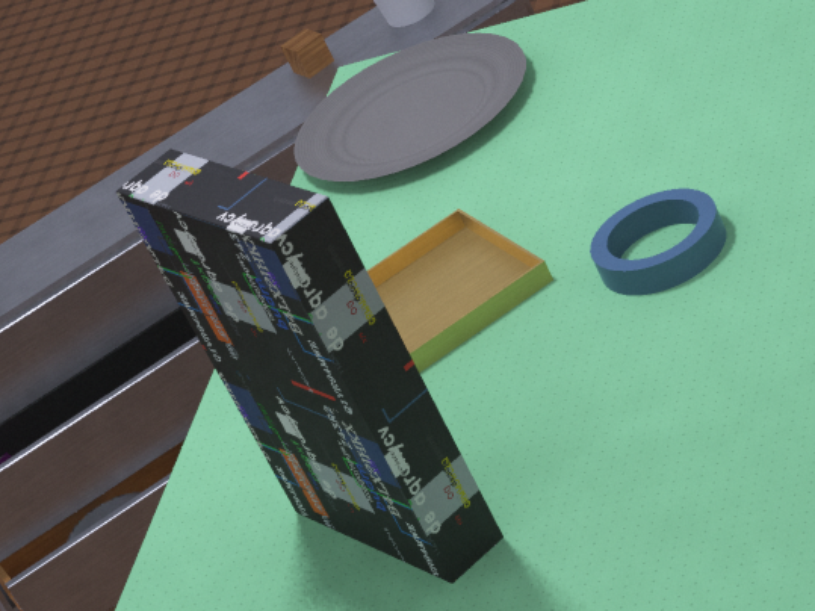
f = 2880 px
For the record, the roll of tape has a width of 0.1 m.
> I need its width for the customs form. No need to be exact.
From what you told me, 0.1 m.
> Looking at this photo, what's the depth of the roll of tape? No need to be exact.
That's 2.2 m.
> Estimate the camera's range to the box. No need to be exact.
It's 1.9 m away.
